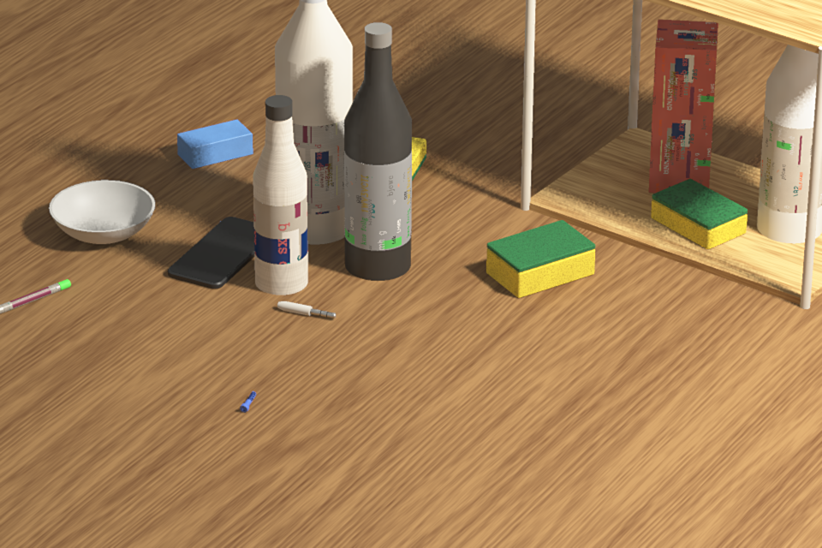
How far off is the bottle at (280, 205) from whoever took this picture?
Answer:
3.85 m.
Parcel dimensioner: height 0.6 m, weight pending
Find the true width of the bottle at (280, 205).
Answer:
0.06 m.
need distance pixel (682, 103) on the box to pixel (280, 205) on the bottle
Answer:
0.51 m.
